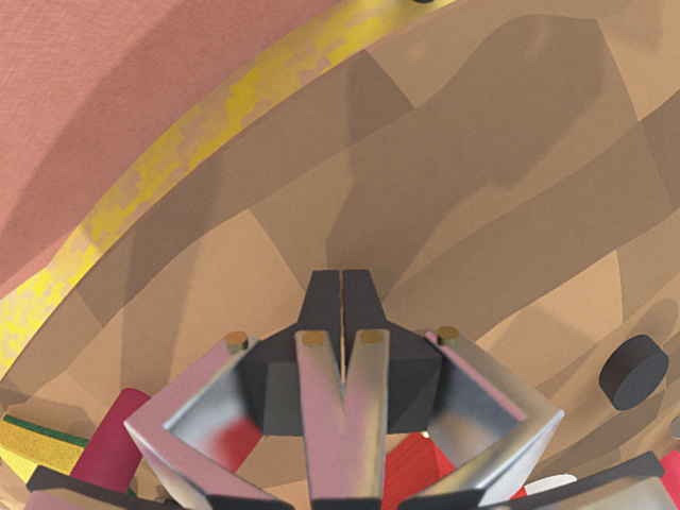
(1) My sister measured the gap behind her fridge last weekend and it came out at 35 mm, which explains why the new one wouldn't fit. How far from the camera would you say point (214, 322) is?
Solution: 115 mm.
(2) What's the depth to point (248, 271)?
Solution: 107 mm.
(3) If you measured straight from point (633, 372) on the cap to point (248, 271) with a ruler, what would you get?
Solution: 158 mm.
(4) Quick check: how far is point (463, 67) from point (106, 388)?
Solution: 193 mm.
